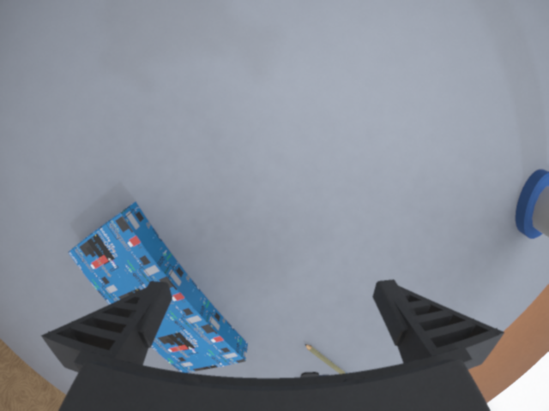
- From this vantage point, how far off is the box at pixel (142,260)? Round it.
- Somewhere near 8 inches.
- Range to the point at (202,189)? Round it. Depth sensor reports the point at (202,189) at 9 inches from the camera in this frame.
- From what you told me, 9 inches.
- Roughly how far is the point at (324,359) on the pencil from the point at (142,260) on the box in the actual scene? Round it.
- Straight line: 11 inches.
